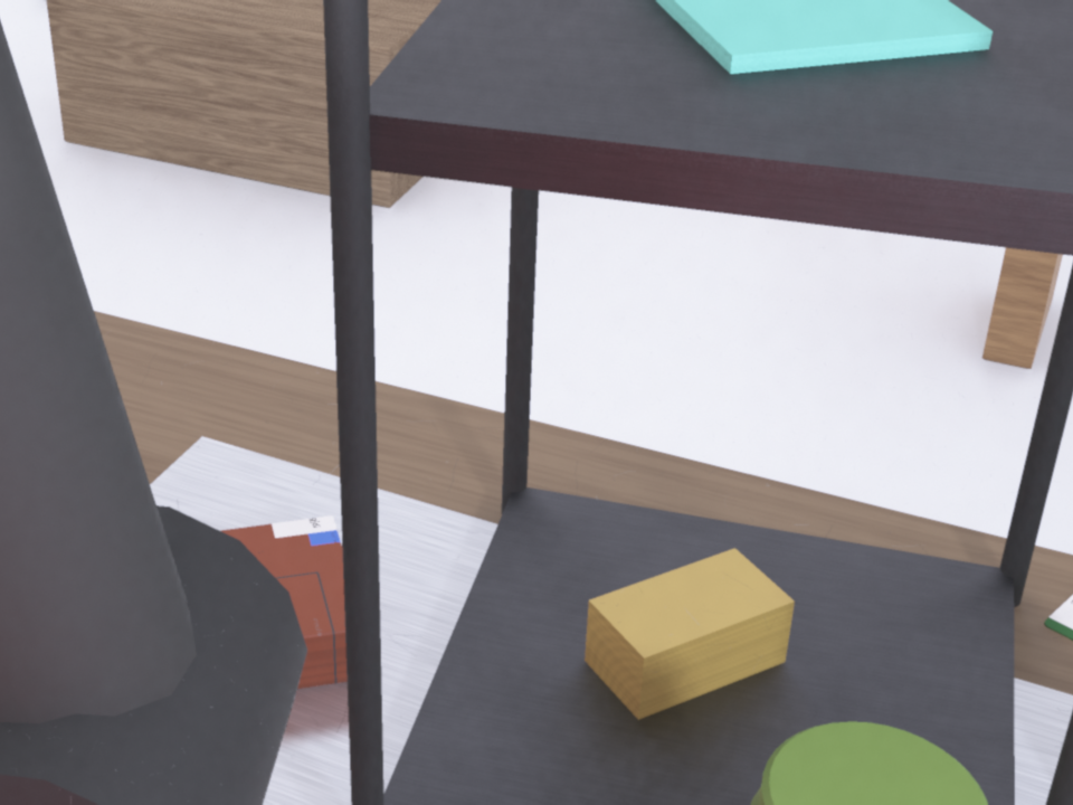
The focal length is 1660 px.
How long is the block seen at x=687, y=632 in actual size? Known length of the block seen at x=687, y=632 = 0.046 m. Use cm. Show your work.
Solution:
Physical size = 4.6 cm (your figure)
Answer: 4.6 cm
